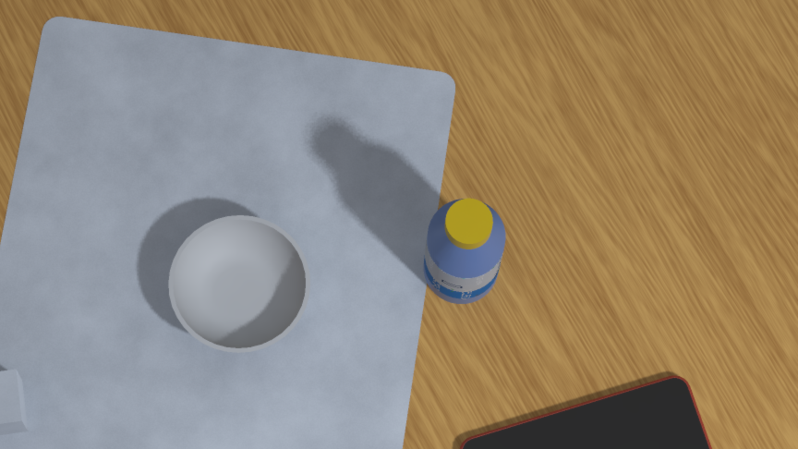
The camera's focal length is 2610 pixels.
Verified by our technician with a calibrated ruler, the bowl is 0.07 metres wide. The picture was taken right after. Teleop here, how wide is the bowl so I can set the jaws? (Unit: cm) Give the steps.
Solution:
True size = 7.0 cm, as given
Answer: 7.0 cm
